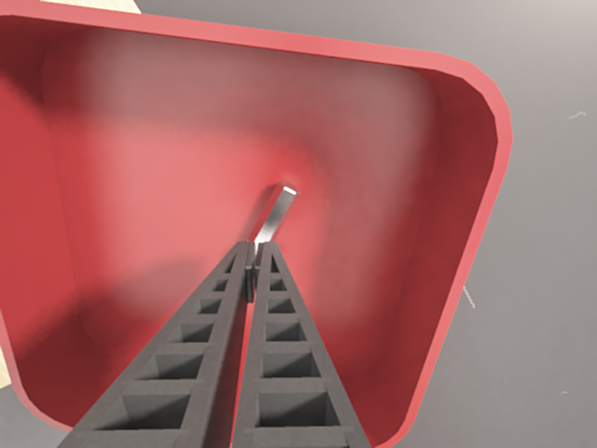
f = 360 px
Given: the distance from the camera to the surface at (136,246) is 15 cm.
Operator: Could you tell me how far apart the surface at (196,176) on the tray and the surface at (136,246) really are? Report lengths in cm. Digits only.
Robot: 4.1
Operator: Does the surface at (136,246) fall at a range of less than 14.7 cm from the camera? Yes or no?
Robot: no
